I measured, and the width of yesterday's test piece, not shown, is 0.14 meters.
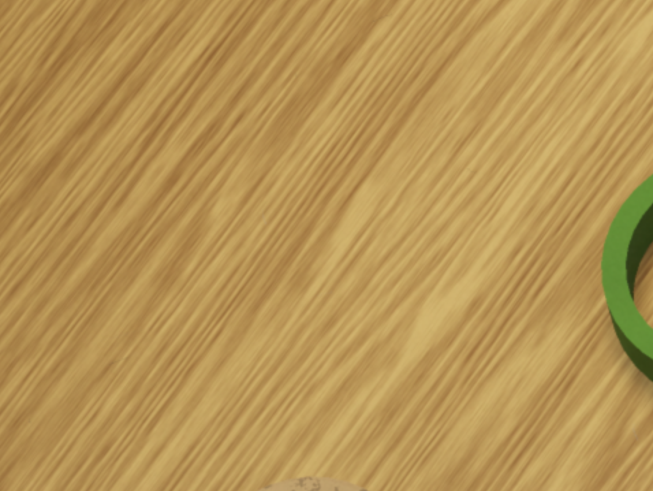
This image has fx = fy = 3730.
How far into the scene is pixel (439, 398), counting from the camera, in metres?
1.37 meters.
